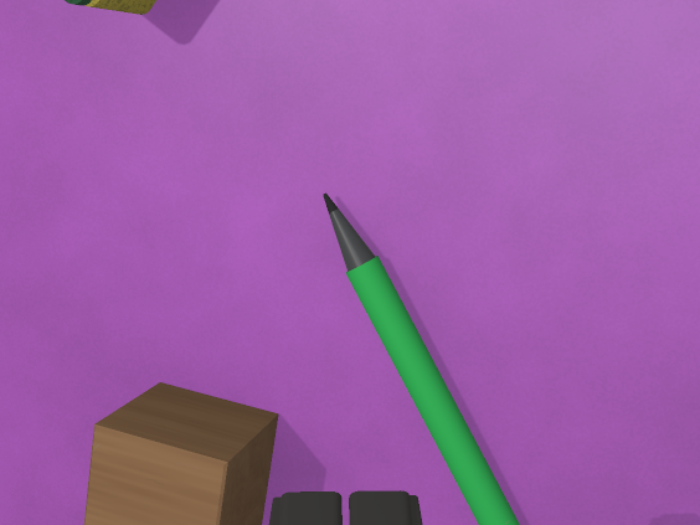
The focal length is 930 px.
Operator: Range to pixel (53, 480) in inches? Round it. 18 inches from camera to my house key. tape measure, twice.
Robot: 11 inches
